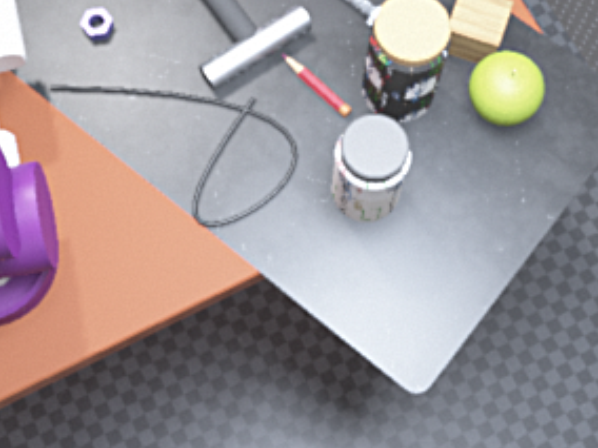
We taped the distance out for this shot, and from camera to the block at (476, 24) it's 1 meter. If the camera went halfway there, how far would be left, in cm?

50

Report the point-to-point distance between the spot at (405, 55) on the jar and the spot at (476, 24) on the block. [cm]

13.5

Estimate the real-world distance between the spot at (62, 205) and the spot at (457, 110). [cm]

36.4

